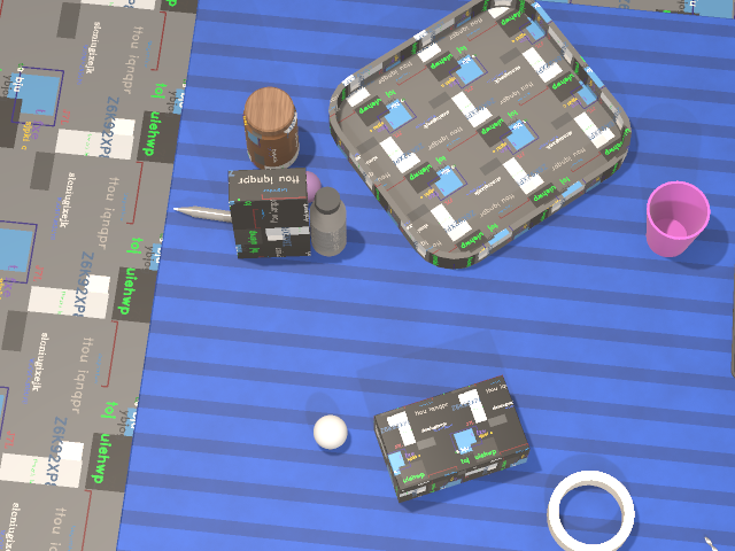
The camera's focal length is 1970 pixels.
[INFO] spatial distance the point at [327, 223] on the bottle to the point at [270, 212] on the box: 0.08 m
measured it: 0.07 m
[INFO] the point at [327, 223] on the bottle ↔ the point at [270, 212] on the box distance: 0.07 m
